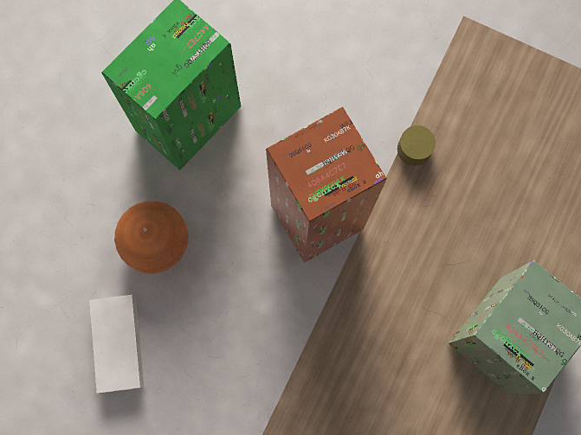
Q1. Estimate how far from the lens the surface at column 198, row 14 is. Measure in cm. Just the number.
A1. 87.9

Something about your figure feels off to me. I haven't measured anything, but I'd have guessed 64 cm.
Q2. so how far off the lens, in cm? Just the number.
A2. 87.9

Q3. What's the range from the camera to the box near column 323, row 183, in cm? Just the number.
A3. 63.5

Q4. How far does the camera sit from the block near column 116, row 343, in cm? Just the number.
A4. 79.2

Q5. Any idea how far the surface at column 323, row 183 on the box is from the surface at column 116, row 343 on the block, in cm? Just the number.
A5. 27.9

